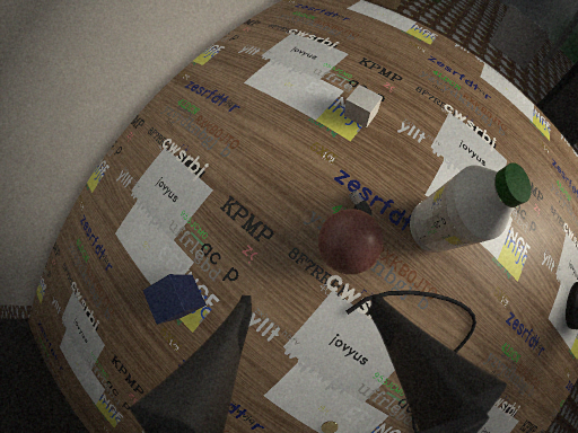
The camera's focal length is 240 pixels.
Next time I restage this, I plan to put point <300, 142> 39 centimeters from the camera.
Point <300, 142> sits 30.4 centimeters from the camera.
